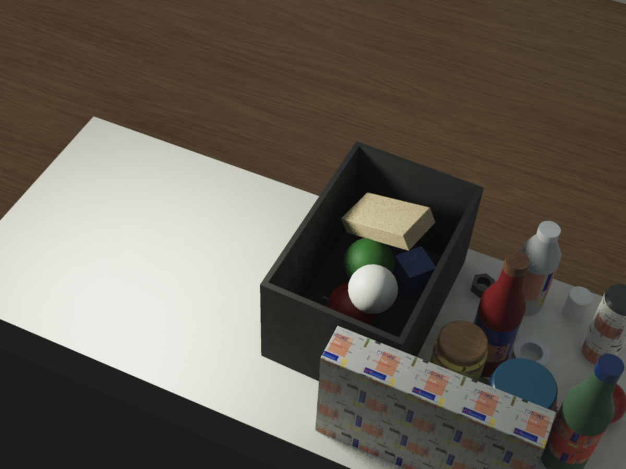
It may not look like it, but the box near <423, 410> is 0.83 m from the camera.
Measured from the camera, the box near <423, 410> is 0.83 m away.
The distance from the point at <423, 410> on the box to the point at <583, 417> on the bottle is 0.147 m.
